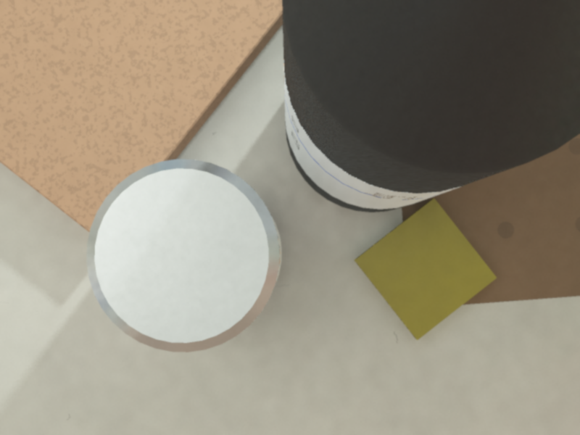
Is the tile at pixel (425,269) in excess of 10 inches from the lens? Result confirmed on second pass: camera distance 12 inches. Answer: Yes.
